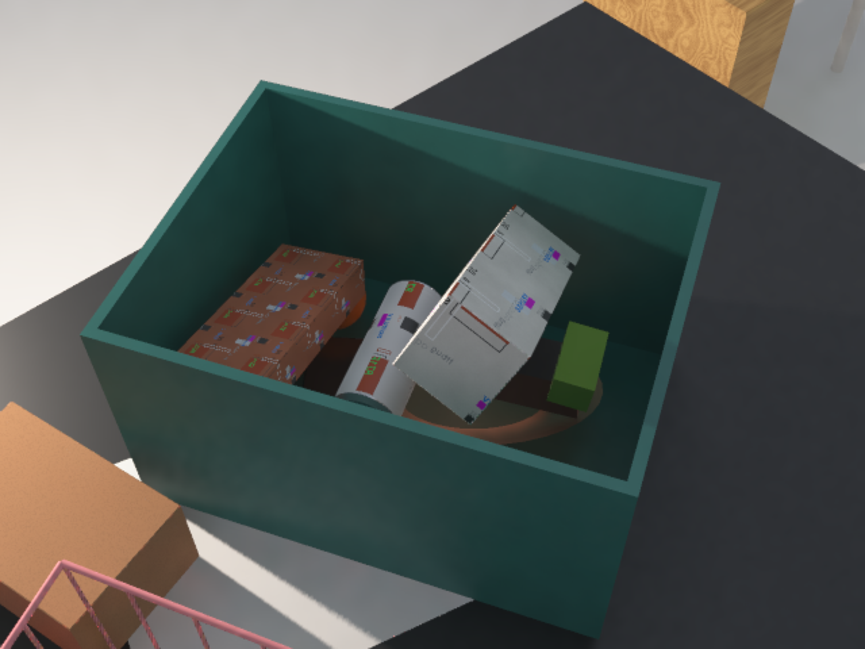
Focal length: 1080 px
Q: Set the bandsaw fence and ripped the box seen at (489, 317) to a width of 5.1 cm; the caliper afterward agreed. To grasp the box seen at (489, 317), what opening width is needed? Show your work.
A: Real size = 5.1 cm (given)
There's nothing to calculate: the width is 5.1 cm.
